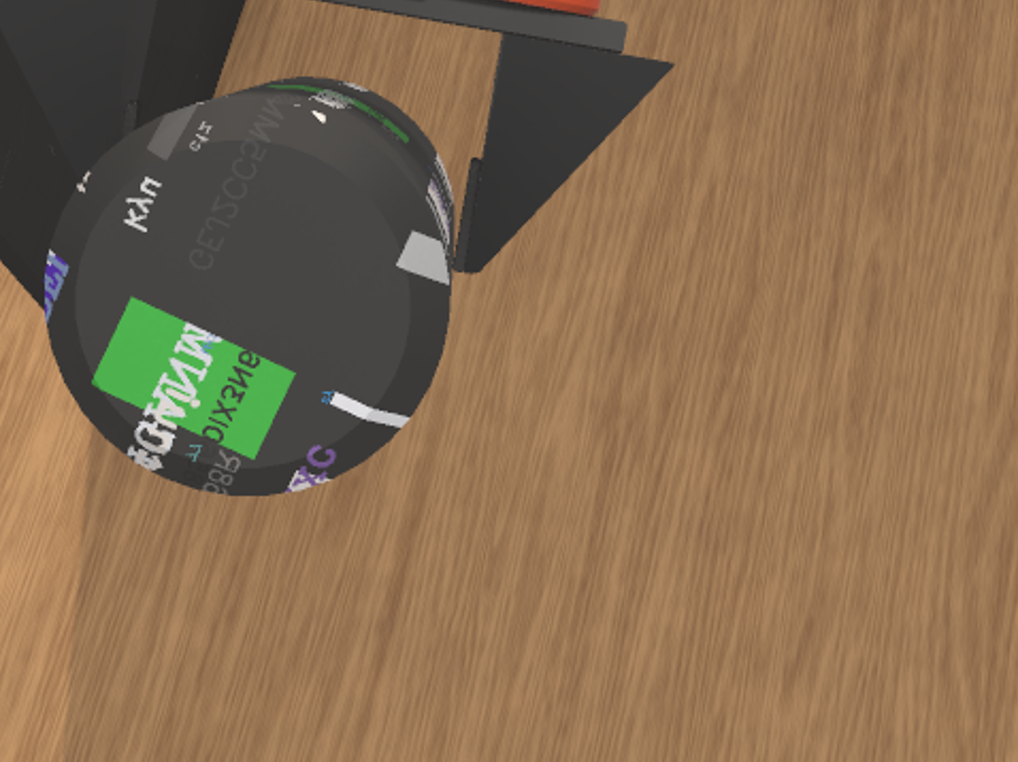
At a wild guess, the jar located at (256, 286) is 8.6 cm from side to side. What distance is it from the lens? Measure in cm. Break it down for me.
Real span ≈ 6.2 cm
Edge pixels: (45, 286), (450, 286)
Span in the image = 450 - 45 = 405 px
Focal length ≈ 1860 px
Distance = focal length · real span / span in the image = 1860 · 6.2 / 405 = 28.5 cm
